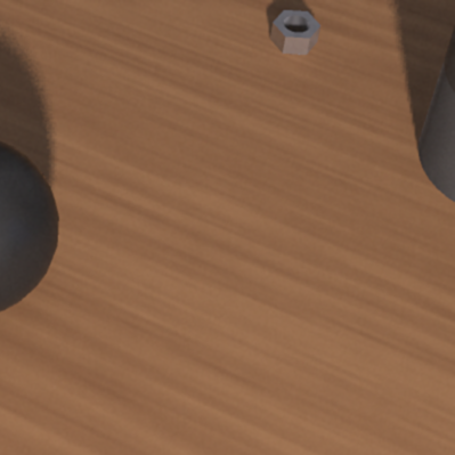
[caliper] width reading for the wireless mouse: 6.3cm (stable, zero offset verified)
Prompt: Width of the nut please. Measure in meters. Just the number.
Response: 0.018

